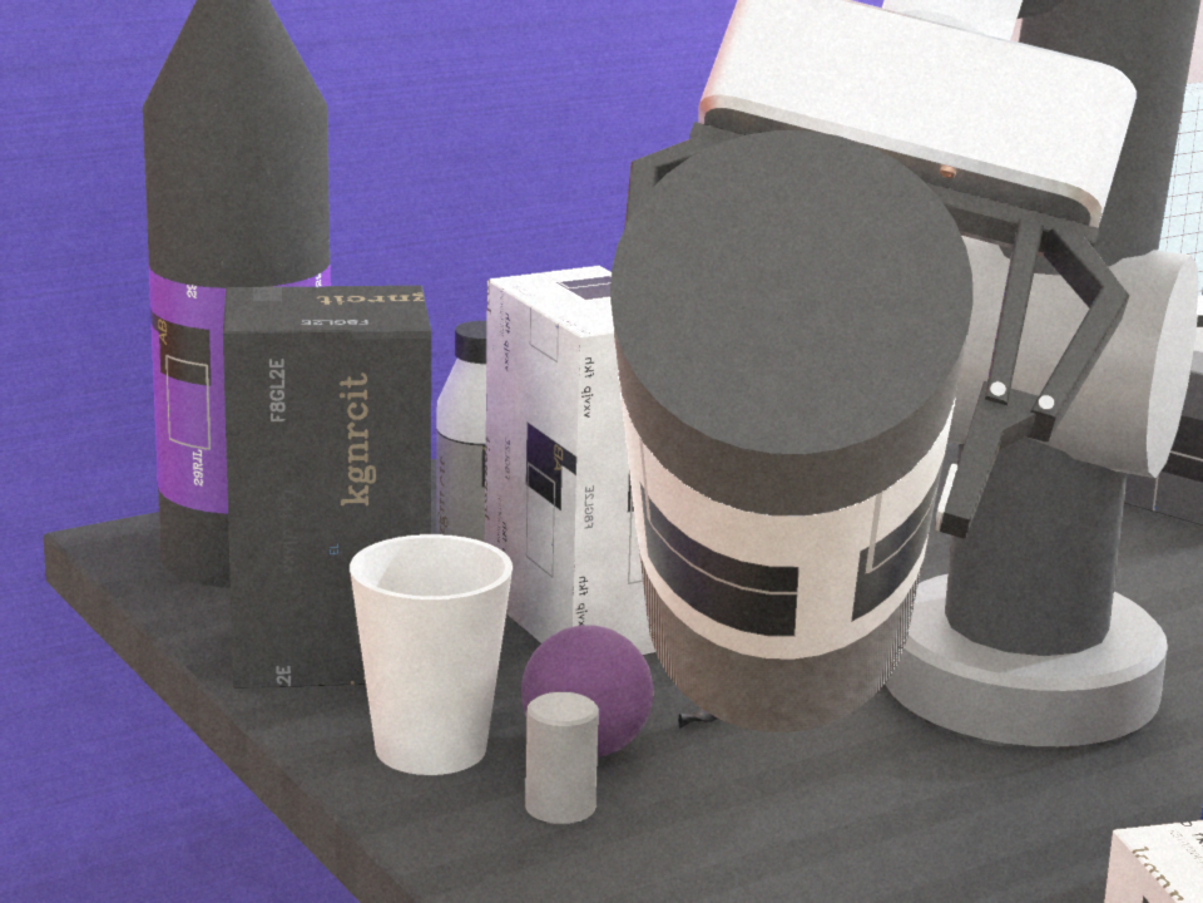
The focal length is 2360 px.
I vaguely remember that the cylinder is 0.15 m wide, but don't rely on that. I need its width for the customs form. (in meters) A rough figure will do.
roughly 0.03 m
